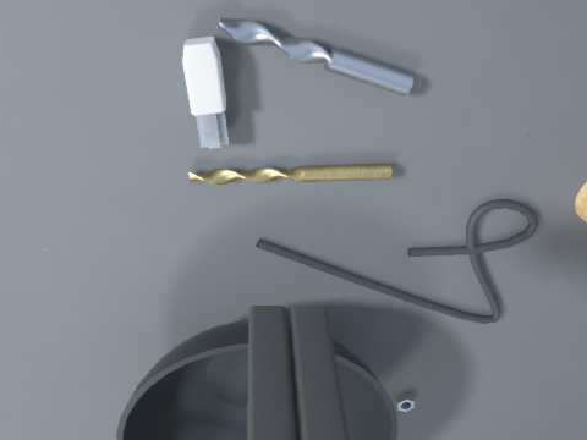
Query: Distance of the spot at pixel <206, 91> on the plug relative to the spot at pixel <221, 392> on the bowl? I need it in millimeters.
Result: roughly 179 millimeters
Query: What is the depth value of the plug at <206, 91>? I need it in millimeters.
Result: Depth: 196 millimeters.
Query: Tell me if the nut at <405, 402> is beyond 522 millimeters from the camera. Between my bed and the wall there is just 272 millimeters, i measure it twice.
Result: No
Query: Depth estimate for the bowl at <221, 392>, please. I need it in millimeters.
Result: Depth: 297 millimeters.
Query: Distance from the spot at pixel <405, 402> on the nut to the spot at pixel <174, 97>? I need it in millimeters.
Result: Looks like 227 millimeters.
